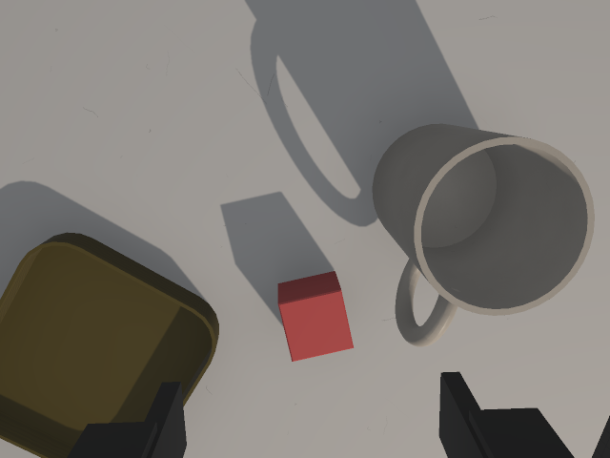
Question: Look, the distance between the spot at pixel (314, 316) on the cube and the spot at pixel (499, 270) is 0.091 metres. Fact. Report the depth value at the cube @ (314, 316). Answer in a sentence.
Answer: The depth is 0.287 metres.

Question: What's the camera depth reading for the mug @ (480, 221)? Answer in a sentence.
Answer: The camera is 0.309 metres from the mug @ (480, 221).

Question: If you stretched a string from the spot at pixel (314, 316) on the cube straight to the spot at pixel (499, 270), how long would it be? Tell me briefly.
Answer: 0.091 metres

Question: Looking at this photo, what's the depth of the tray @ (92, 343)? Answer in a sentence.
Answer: The camera is 0.315 metres from the tray @ (92, 343).

